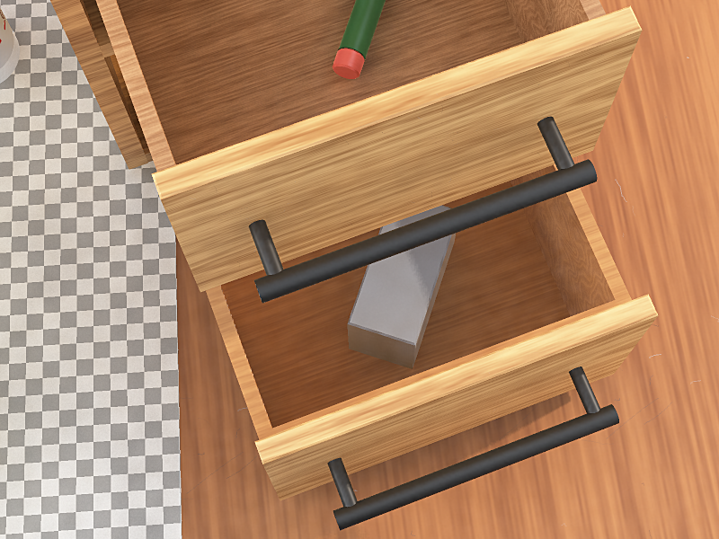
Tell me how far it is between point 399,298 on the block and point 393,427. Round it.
Roughly 9 centimetres

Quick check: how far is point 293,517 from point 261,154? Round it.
Roughly 31 centimetres

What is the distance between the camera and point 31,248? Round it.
Roughly 83 centimetres

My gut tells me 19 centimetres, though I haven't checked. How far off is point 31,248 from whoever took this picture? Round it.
Roughly 83 centimetres

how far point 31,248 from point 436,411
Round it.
Roughly 30 centimetres

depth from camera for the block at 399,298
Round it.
Roughly 74 centimetres

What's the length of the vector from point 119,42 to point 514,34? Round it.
Roughly 22 centimetres

